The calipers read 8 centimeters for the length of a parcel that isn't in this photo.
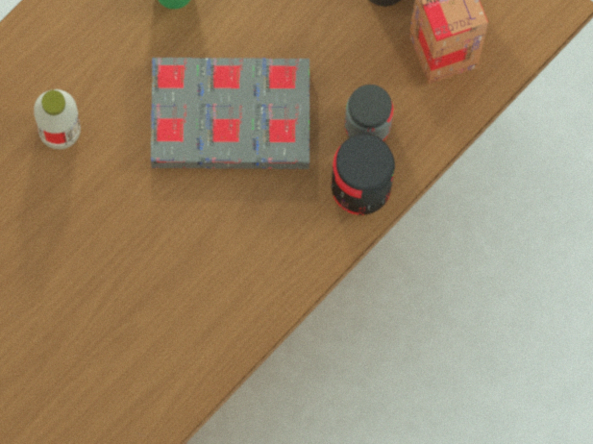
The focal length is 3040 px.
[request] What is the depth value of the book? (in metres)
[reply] 3.91 m
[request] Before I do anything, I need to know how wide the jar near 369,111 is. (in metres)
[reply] 0.06 m
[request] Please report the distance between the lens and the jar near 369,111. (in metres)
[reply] 3.85 m
